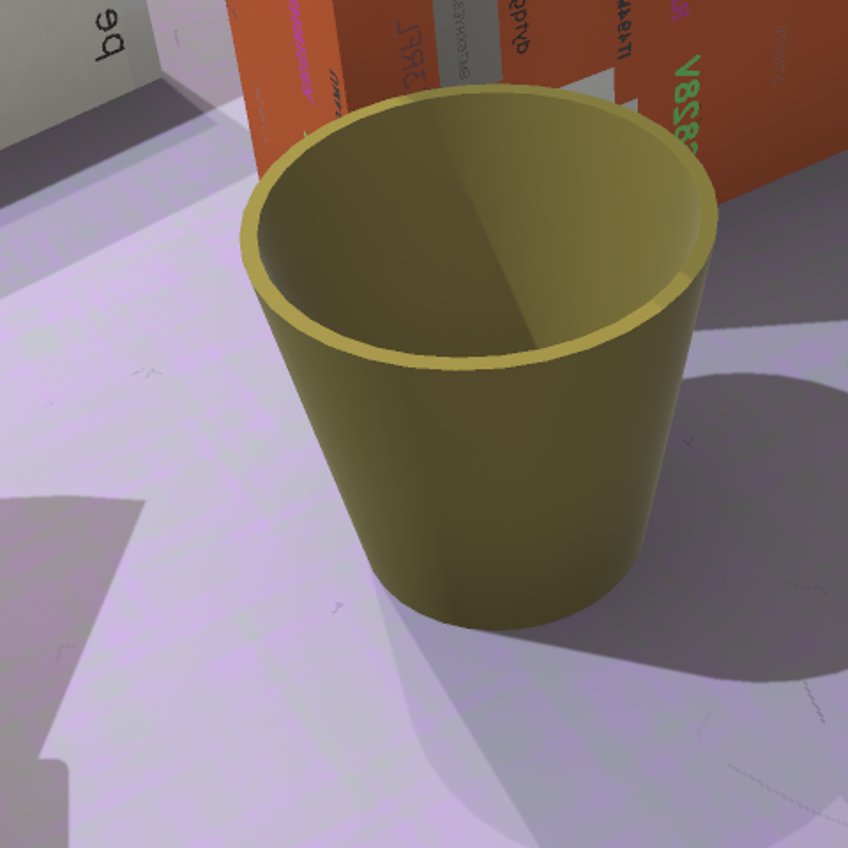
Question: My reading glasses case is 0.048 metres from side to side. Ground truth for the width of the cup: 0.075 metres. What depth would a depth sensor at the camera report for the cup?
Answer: 0.342 metres.

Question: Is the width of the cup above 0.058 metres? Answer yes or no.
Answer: Yes.

